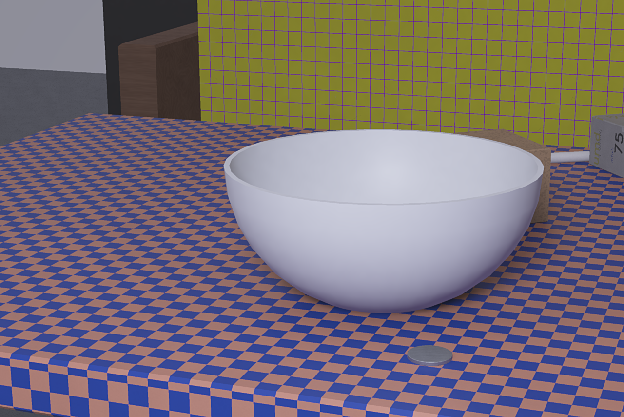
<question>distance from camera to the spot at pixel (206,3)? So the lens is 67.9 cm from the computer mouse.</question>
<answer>It's 140.4 cm away.</answer>
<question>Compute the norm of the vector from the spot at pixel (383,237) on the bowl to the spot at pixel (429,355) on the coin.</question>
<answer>About 6 cm, straight-line.</answer>
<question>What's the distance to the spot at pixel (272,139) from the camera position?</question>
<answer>It's 72.8 cm away.</answer>
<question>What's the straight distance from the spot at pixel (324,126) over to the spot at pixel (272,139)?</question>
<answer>Looks like 66.9 cm.</answer>
